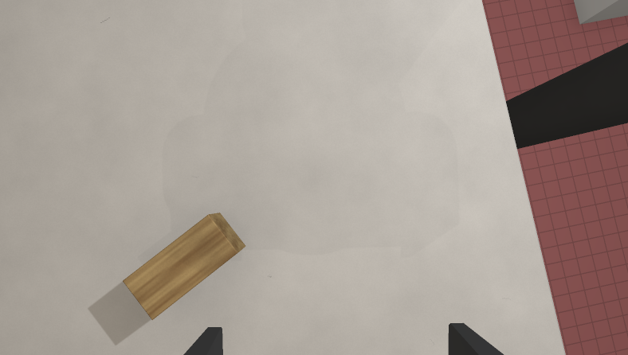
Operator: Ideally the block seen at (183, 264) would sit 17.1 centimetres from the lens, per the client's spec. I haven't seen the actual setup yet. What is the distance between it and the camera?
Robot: 19.3 centimetres
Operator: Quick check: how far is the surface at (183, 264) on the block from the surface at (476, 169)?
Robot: 18.3 centimetres
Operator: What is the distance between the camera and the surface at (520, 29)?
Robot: 115.2 centimetres
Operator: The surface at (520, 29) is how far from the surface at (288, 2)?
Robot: 118.3 centimetres
